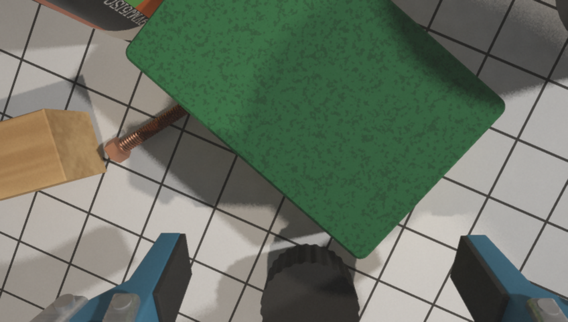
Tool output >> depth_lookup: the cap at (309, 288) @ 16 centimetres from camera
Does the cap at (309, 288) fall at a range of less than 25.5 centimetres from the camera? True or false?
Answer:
true
